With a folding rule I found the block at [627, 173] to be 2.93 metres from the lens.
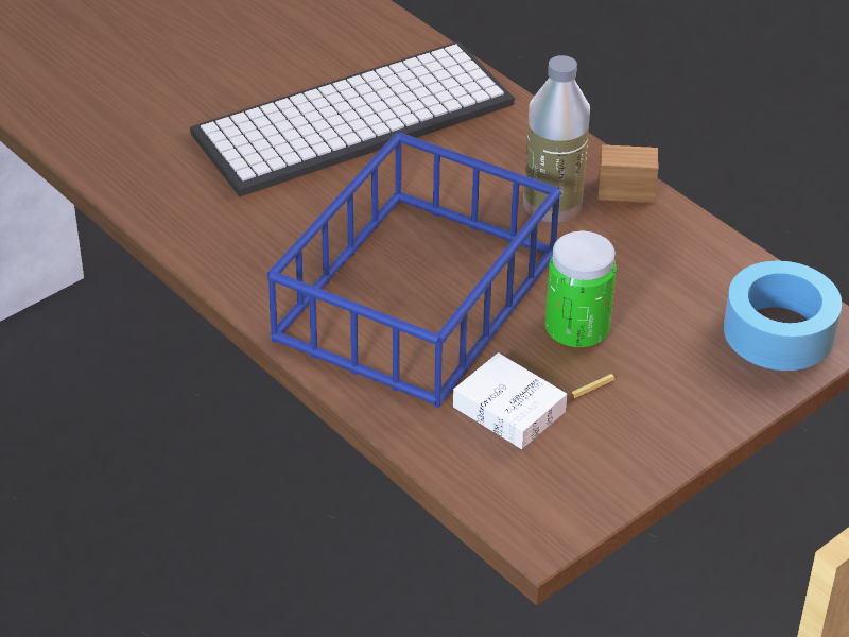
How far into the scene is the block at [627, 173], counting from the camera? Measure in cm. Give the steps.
Depth = 293.0 cm (as stated)
No estimate is needed, so the answer is 293.0 cm.
